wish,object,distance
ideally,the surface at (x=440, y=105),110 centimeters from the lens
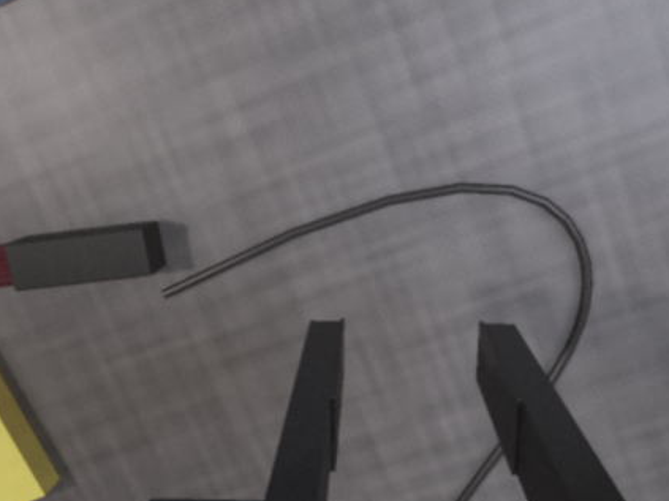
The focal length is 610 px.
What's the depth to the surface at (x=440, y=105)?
16.6 centimeters.
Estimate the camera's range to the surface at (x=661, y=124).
16.1 centimeters or so.
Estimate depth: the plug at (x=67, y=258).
Maybe 17.5 centimeters.
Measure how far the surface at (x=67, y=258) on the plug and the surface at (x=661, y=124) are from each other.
roughly 16.9 centimeters
